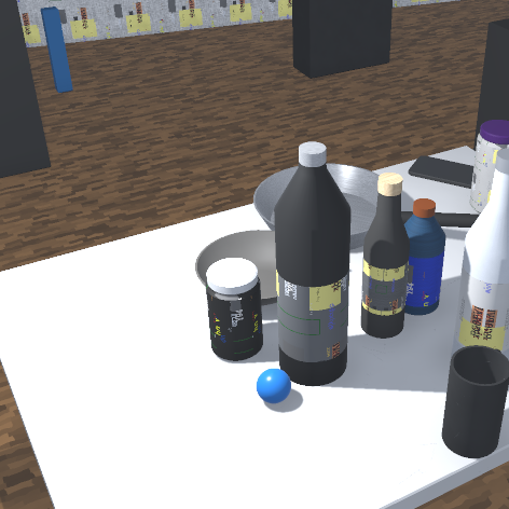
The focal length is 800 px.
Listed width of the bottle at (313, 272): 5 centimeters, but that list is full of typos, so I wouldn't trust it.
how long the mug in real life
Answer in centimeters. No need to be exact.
Approximately 13 centimeters

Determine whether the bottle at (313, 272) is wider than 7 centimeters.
Yes

